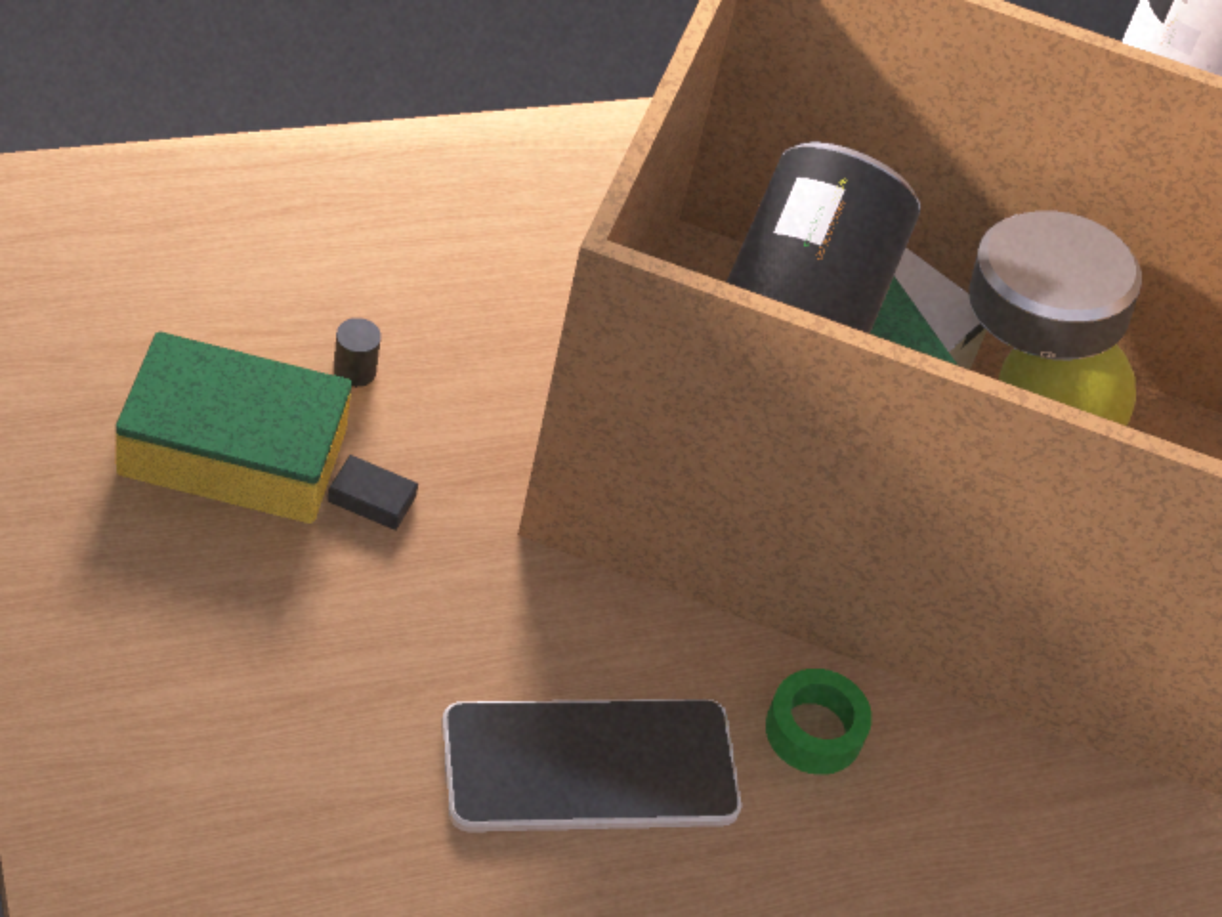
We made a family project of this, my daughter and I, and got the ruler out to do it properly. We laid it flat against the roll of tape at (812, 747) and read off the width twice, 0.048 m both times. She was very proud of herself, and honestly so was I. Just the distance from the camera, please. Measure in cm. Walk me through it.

Physical size = 4.8 cm, as given
Edge pixels: (774, 701), (864, 742)
Size in pixels = sqrt((864 - 774)^2 + (742 - 701)^2) = 99 px
Focal length ≈ 2340 px
Distance from the camera = focal length * physical size / size in pixels = 2340 * 4.8 / 99 = 113.5 cm
